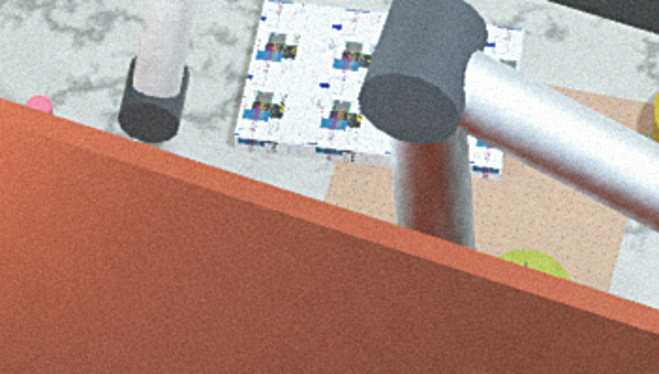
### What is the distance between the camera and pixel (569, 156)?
~2.86 m

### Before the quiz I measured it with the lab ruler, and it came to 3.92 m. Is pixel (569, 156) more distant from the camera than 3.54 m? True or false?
true

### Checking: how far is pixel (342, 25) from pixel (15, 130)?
~1.06 m

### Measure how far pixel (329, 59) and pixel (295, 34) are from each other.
~0.06 m

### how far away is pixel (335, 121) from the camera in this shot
~4.89 m

